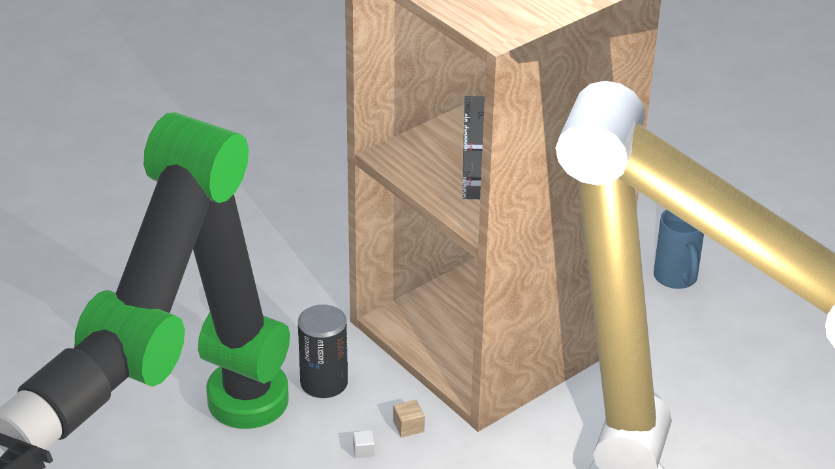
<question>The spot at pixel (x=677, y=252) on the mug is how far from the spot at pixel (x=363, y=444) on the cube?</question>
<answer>57 cm.</answer>
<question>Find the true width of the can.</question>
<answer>6 cm.</answer>
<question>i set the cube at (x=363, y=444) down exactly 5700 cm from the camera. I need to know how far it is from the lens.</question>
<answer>5700 cm can't be right. It looks like about 231 cm.</answer>
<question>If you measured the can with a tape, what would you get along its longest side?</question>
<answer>13 cm.</answer>
